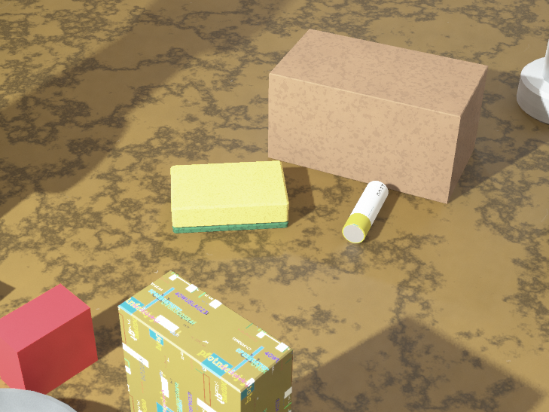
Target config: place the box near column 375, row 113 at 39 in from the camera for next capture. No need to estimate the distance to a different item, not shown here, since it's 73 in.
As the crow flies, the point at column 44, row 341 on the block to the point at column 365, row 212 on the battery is 12 in.
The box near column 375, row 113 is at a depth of 34 in.
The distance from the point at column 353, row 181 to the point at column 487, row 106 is 8 in.
